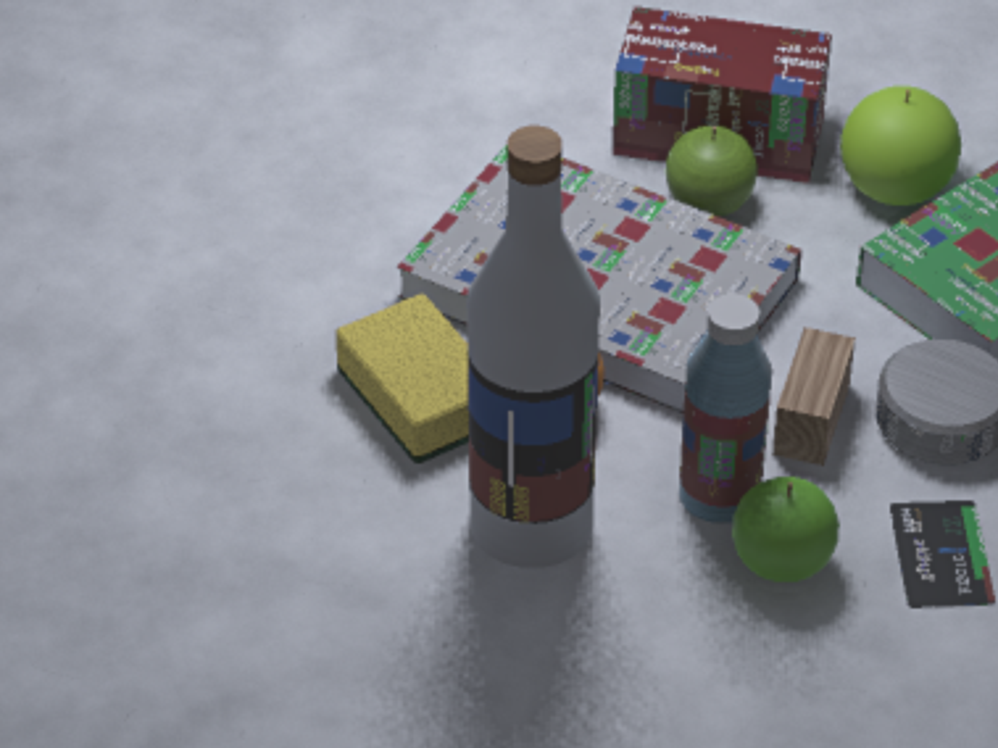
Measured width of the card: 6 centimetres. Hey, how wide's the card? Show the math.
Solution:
Actual span = 6.0 cm (from the question)
Answer: 6.0 cm
